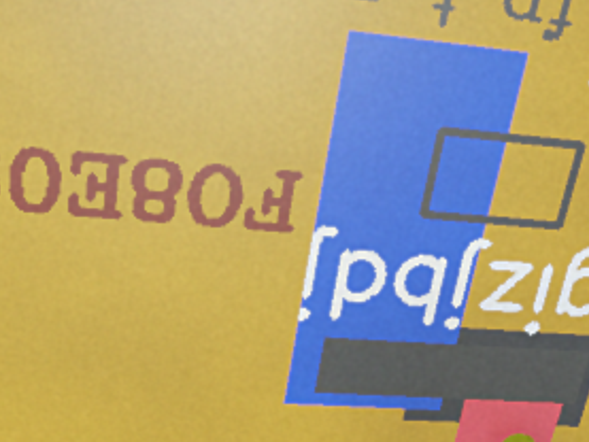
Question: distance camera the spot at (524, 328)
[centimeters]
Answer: approx. 26 centimetres

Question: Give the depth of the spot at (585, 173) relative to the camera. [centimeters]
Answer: approx. 24 centimetres

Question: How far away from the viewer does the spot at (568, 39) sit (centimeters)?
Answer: approx. 23 centimetres

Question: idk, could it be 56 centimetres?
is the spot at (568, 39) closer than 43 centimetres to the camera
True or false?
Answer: true

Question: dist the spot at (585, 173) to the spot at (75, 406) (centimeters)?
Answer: approx. 12 centimetres

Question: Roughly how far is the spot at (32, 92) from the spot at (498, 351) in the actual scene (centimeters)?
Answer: approx. 11 centimetres

